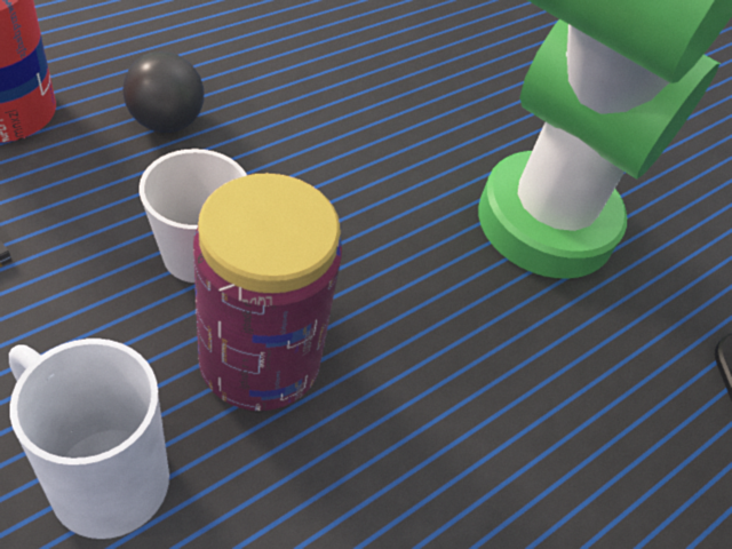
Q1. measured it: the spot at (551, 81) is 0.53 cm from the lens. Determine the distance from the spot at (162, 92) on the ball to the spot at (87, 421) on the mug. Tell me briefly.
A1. About 0.28 meters.

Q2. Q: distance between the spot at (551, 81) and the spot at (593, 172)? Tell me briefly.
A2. ~0.08 meters

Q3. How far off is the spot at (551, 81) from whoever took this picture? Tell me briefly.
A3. Roughly 0.53 meters. The 0.53 cm figure must have the wrong number or unit.

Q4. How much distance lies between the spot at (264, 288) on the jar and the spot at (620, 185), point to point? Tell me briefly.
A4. The distance is about 0.43 meters.

